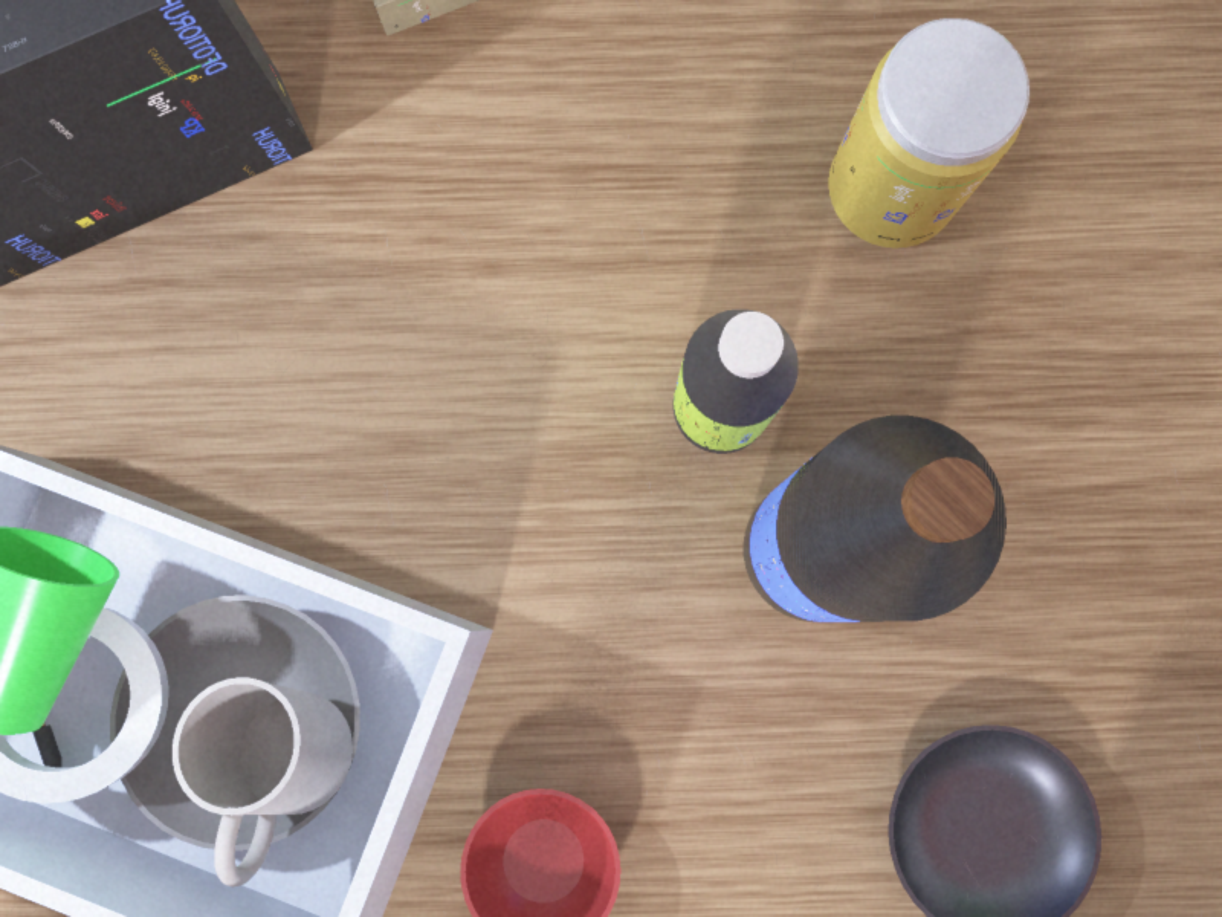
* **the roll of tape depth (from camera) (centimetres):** 67.3
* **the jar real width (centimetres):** 7.8
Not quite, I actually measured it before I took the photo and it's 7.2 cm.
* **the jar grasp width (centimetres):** 7.2
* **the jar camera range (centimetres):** 58.3
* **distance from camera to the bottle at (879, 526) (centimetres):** 44.2
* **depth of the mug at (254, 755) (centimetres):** 64.4
